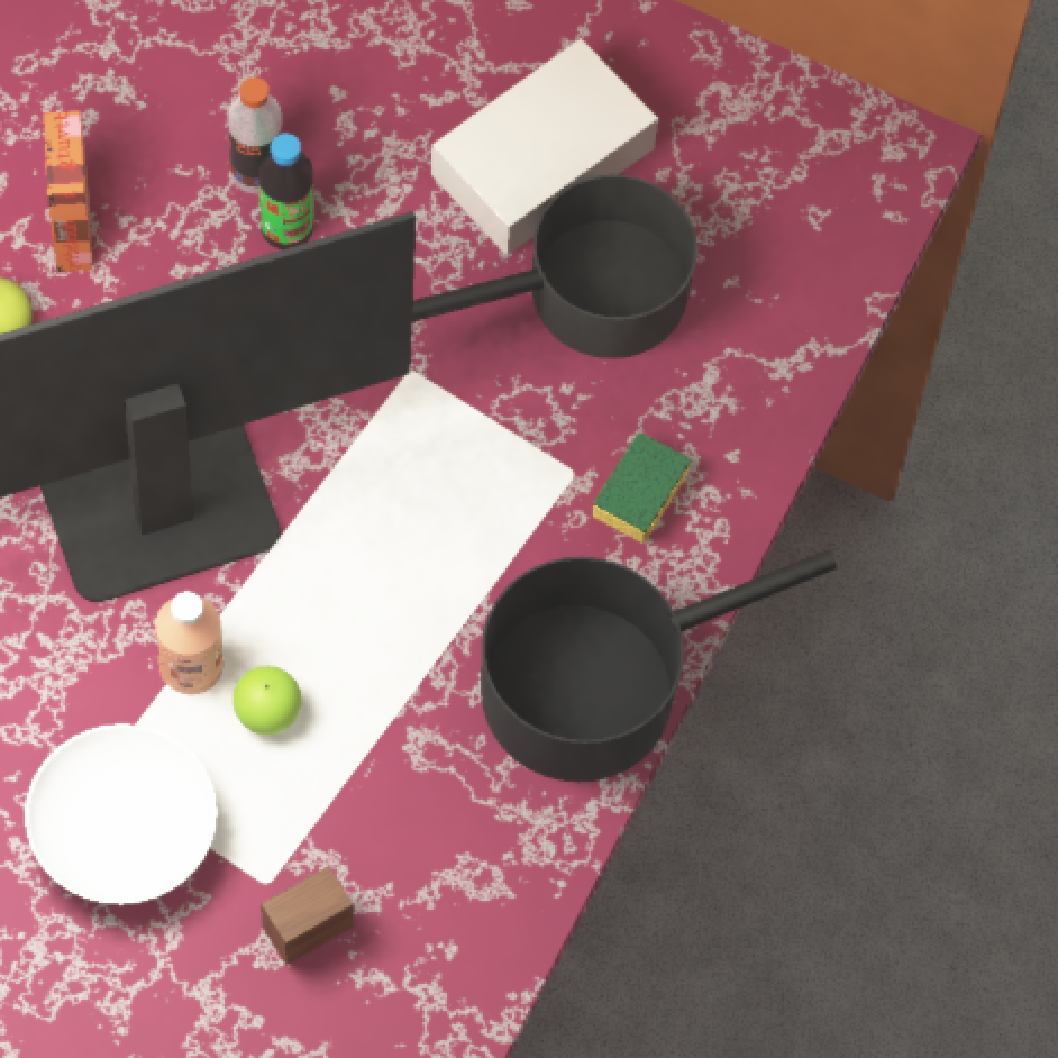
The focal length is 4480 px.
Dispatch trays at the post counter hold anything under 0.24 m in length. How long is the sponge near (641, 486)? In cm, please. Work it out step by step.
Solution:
Depth ≈ 459.4 cm
Opposite edges: (616, 527), (666, 447)
Size in the image = √((666 - 616)² + (527 - 447)²) = 94 px
True size = depth · size in the image / focal length = 459.4 · 94 / 4480 = 9.6 cm
